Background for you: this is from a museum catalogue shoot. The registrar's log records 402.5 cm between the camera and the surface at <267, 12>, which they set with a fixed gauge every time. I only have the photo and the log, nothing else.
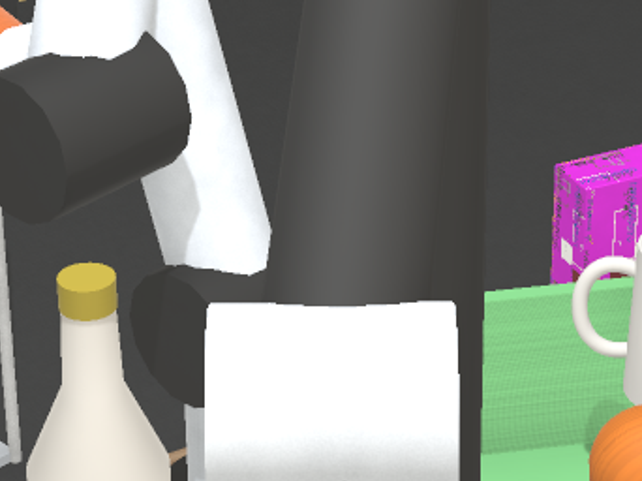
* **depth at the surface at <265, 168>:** 356.2 cm
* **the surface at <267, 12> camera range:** 402.5 cm
